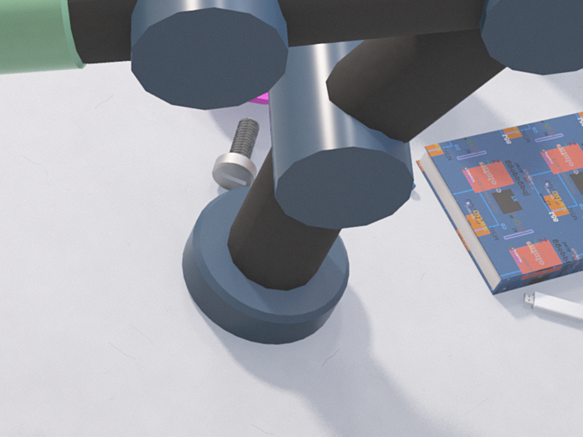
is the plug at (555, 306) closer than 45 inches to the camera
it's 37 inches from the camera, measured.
yep

